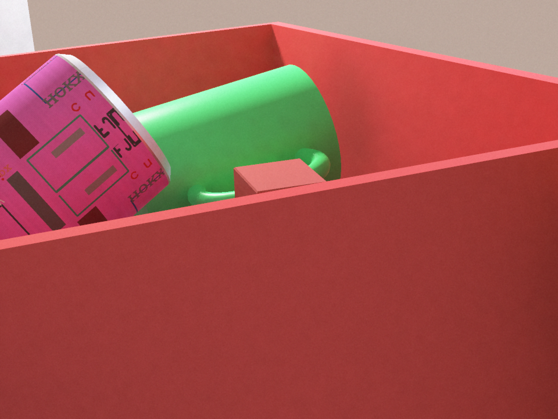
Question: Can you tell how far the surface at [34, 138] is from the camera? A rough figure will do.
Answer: Approximately 40 centimetres.

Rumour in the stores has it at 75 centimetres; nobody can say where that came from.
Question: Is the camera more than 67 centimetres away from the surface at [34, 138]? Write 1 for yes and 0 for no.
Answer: 0

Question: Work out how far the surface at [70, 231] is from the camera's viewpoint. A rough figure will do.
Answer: It's 25 centimetres away.

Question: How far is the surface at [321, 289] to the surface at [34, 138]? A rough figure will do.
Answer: It comes to 17 centimetres.

